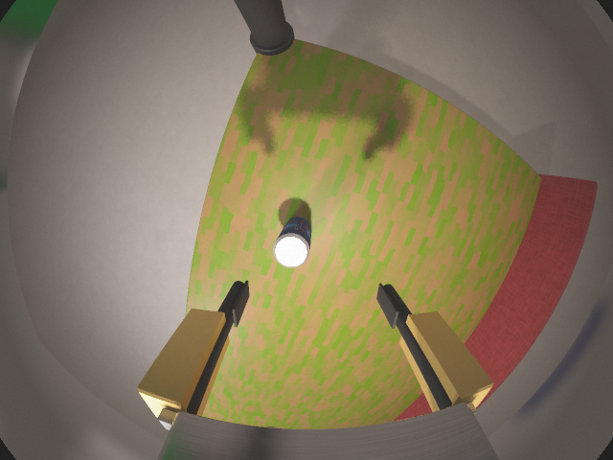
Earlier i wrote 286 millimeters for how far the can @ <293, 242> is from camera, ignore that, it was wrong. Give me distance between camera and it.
321 millimeters.
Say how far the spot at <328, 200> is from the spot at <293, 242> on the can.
approx 151 millimeters
